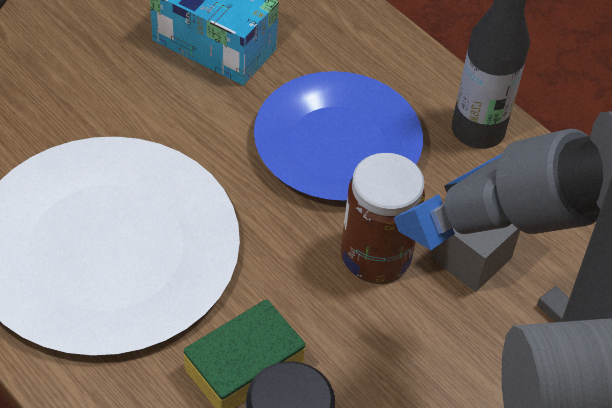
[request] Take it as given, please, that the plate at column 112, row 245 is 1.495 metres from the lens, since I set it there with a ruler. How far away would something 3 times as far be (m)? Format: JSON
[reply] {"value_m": 4.485}
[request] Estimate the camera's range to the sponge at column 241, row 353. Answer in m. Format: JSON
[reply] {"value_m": 1.37}
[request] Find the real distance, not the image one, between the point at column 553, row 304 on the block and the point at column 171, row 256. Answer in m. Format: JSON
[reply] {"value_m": 0.449}
